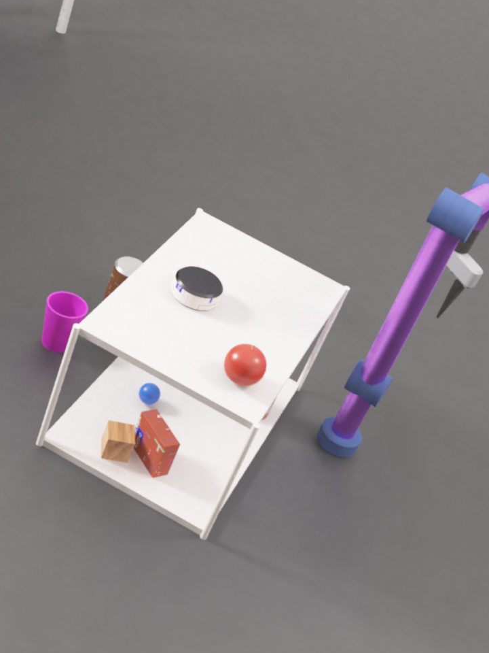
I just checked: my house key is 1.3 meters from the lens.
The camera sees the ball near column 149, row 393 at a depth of 1.94 meters.
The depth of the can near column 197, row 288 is 1.79 meters.
